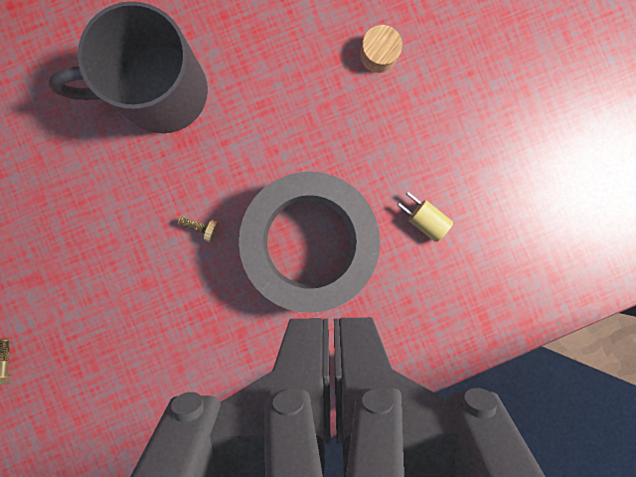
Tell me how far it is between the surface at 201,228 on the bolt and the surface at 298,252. 8.9 centimetres.
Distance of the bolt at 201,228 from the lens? 41.1 centimetres.
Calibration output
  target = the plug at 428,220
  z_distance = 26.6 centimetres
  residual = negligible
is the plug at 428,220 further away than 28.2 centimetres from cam No.
